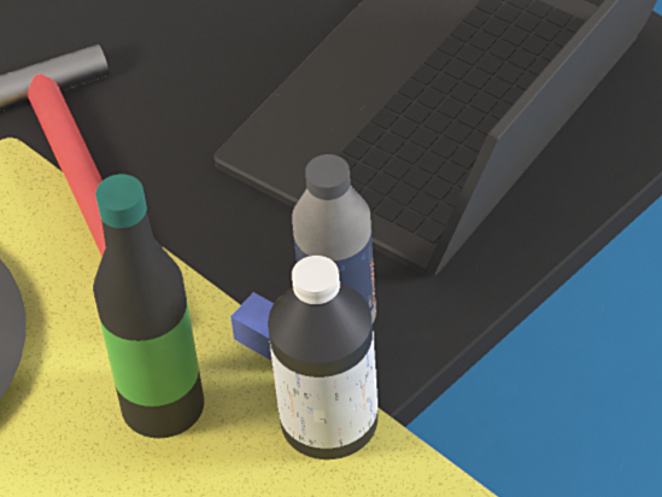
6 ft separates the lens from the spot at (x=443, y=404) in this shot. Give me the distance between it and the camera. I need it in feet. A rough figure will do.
6 ft.
